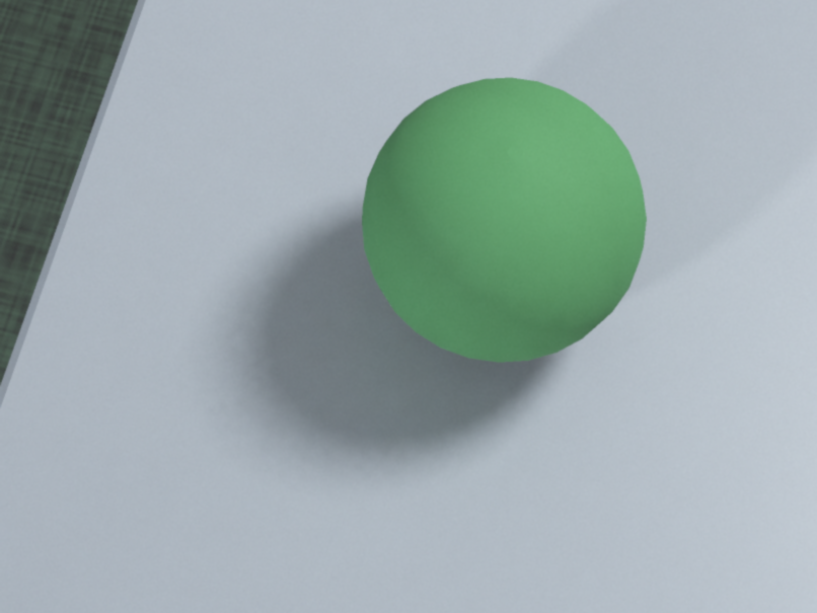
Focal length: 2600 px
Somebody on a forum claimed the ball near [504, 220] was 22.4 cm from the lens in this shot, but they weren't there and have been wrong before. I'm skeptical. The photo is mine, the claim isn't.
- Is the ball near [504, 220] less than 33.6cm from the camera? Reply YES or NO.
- NO.
